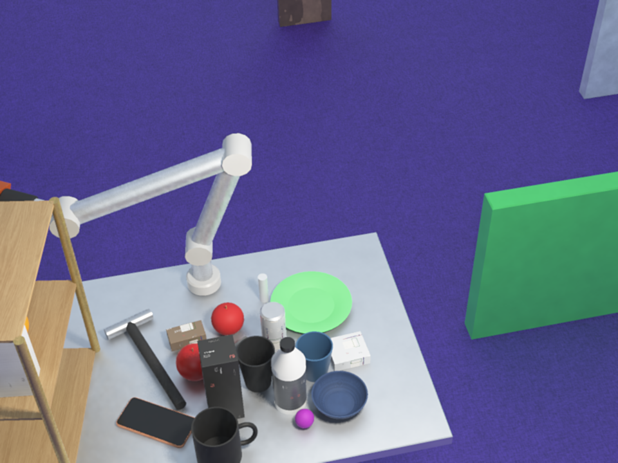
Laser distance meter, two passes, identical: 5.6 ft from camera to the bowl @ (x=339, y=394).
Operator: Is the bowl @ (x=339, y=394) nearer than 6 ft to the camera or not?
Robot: Yes
